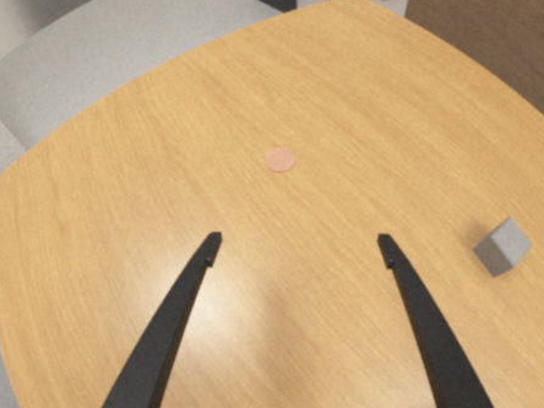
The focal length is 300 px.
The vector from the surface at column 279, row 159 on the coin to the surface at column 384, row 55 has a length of 0.197 meters.
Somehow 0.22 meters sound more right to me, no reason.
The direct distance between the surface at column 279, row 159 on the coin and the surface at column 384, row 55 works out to 0.197 meters.
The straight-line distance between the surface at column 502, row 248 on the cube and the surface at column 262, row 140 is 0.205 meters.
